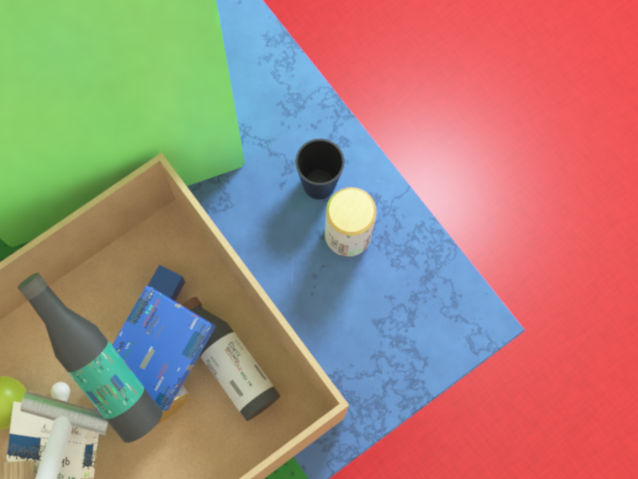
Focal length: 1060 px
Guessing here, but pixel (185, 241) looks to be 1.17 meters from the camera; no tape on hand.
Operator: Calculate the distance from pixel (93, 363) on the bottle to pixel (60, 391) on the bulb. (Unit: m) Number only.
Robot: 0.21
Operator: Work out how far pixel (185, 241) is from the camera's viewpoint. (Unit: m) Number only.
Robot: 1.5
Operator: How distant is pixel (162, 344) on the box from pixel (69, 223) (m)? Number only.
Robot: 0.19
